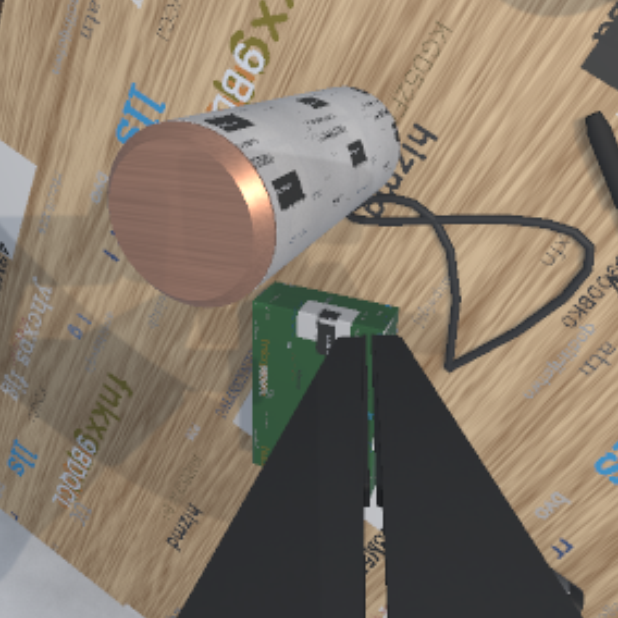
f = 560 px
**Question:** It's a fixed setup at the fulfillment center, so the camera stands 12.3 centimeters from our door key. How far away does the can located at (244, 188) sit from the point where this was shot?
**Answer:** Roughly 14.1 centimeters from the viewpoint.

